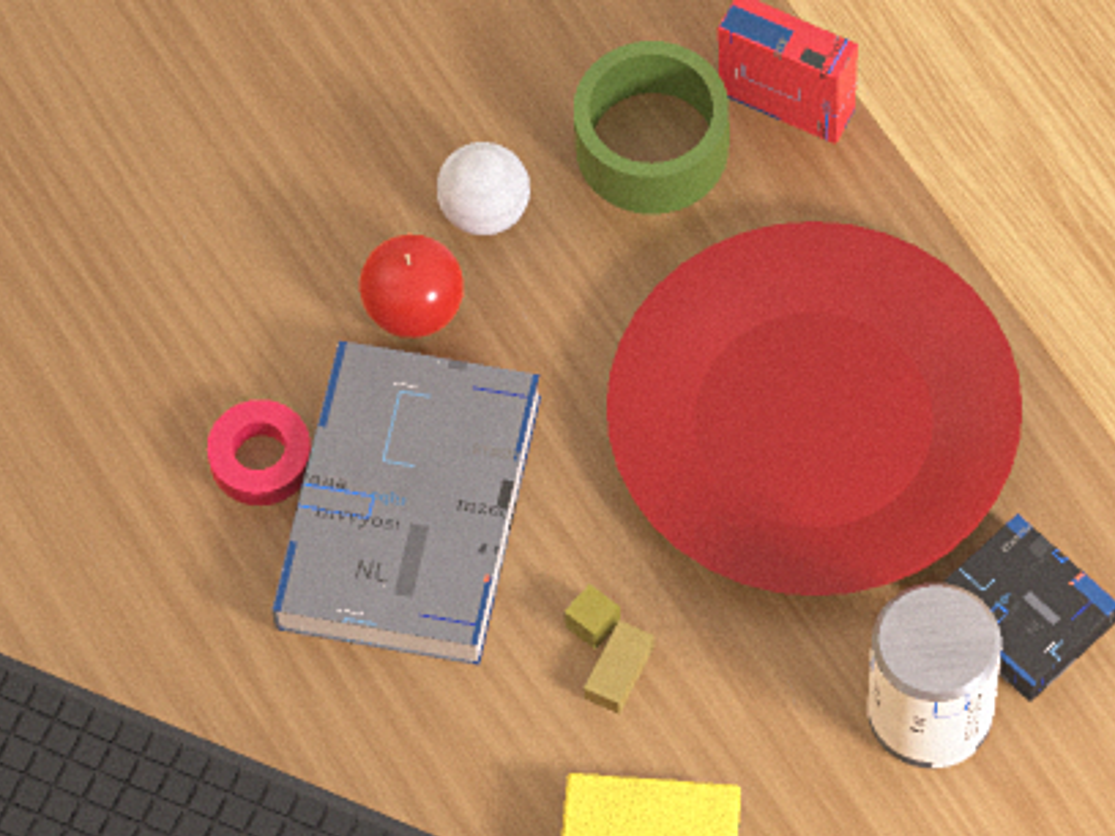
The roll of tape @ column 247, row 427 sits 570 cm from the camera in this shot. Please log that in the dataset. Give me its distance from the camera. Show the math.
Depth ~ 570.0 cm, as given
There's nothing to calculate: the depth is 570.0 cm.
